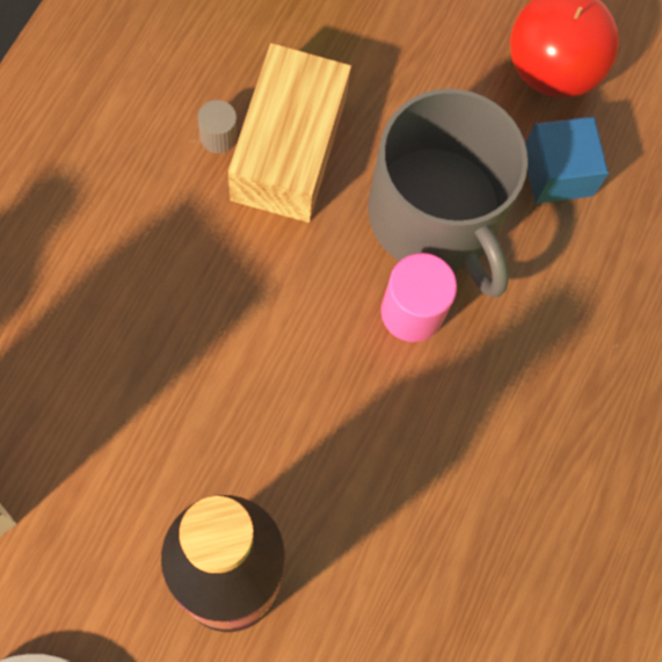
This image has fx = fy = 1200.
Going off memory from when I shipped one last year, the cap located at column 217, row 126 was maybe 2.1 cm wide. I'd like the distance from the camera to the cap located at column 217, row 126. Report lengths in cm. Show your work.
Physical span ≈ 2.3 cm
Edges: (199, 126), (235, 126)
Apparent span = 235 − 199 = 36 px
Distance from the camera = focal length × physical span ÷ apparent span = 1200 × 2.3 ÷ 36 = 76.7 cm
